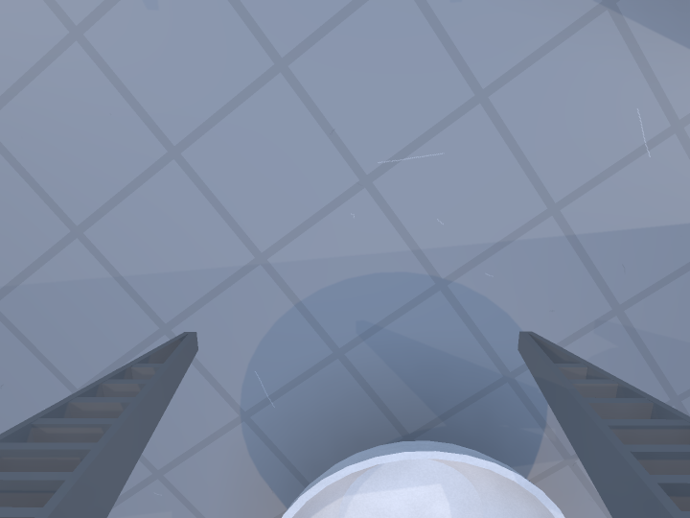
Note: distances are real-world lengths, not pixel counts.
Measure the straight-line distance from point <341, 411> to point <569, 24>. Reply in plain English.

As the crow flies, point <341, 411> to point <569, 24> is 16 cm.

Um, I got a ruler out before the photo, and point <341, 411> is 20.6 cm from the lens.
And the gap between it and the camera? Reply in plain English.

The range from the camera to point <341, 411> is 20.6 cm.

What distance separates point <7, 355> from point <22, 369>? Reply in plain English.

The direct distance between point <7, 355> and point <22, 369> works out to 0.8 cm.

